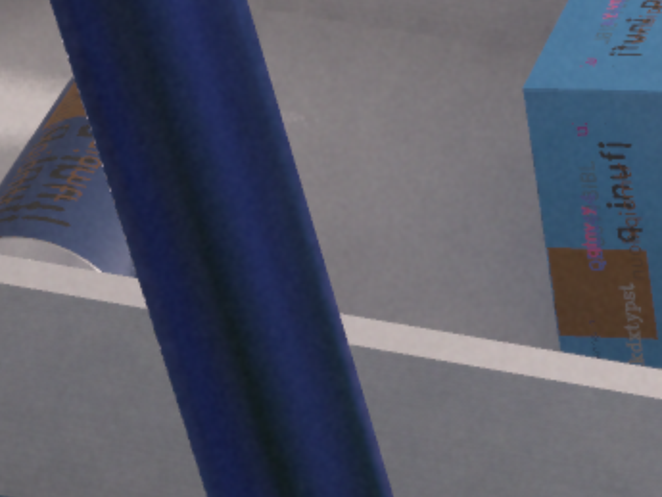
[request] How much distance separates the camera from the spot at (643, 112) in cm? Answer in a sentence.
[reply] I'd say 144 centimetres.
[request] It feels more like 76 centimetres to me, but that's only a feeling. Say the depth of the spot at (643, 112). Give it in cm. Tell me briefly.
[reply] Looks like 144 centimetres.
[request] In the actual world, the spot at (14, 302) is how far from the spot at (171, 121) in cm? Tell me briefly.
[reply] About 38 centimetres, straight-line.
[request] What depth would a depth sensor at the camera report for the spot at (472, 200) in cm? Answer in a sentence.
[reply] I'd estimate 158 centimetres.
